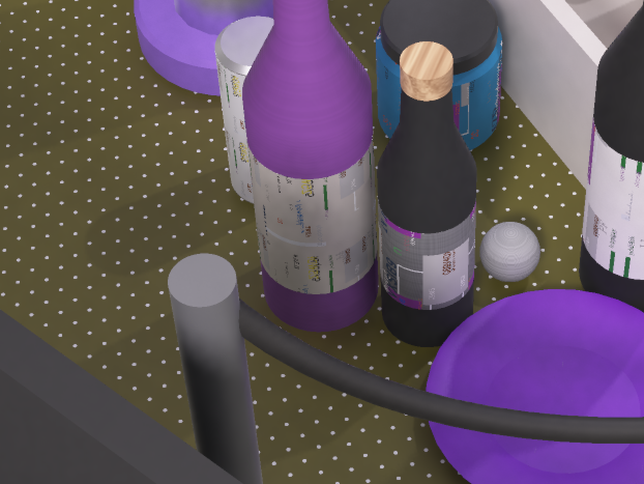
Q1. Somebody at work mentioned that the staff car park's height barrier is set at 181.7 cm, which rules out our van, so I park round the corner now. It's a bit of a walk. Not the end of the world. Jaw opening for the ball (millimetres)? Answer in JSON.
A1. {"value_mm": 38}

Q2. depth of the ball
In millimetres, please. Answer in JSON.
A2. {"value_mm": 1279}

